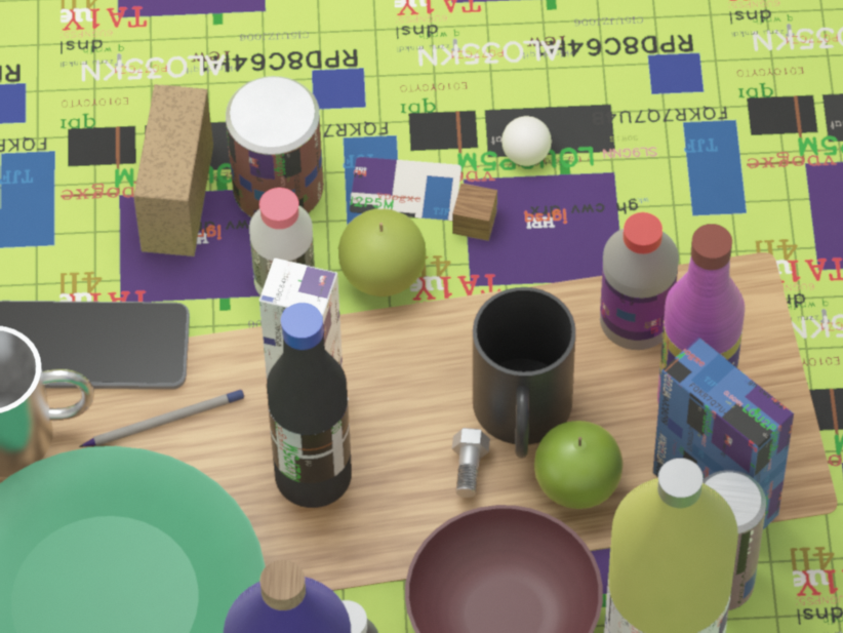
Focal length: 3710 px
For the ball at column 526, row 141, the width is 4 centimetres.
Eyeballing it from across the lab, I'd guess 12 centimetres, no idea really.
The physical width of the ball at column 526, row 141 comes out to 4 centimetres.
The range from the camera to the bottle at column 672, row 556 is 255 centimetres.
